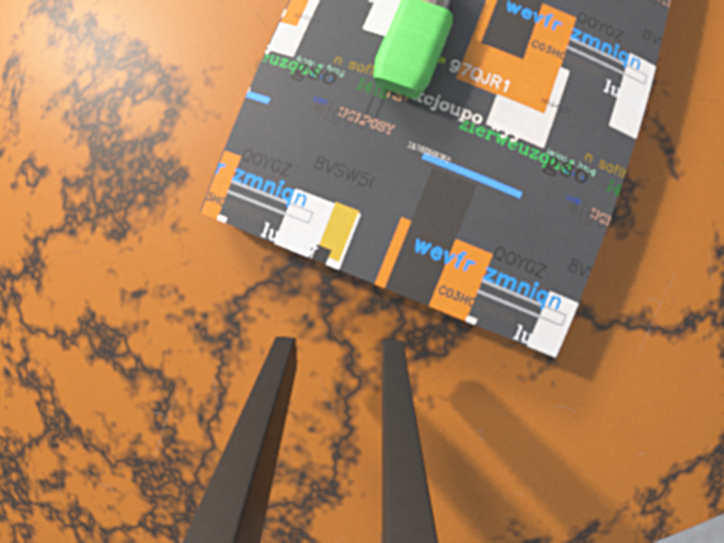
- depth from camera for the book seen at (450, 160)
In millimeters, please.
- Somewhere near 159 mm.
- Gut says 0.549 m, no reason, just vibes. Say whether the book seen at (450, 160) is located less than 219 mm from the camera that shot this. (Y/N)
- Y.
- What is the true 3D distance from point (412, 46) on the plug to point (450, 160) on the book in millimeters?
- Roughly 39 mm in a straight line.
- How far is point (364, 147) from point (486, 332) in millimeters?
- Roughly 79 mm.
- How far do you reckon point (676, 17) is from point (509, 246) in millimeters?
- roughly 130 mm
